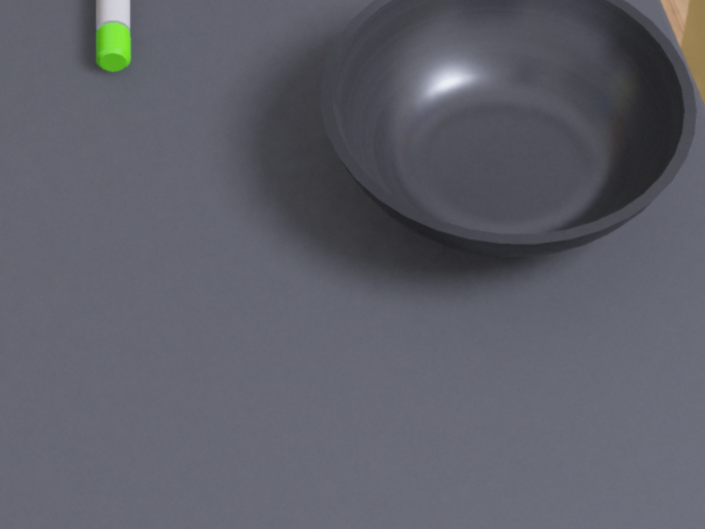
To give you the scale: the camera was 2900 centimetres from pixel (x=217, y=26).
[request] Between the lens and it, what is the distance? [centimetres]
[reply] It looks closer to 68.3 centimetres, so I'd double-check that 2900 centimetres.
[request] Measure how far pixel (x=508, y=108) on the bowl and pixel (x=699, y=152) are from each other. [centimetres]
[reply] 5.1 centimetres
